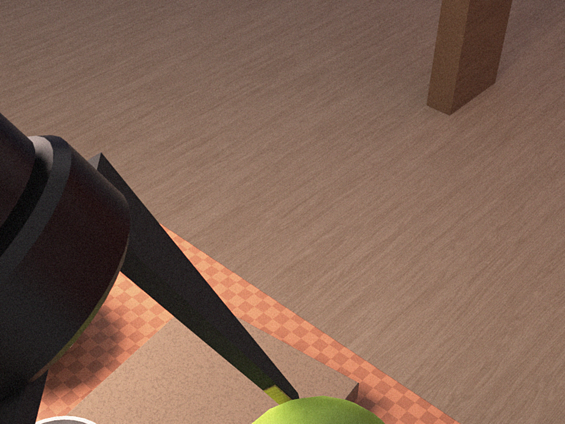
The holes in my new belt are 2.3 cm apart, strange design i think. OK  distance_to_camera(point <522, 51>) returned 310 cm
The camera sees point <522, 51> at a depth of 310 cm.
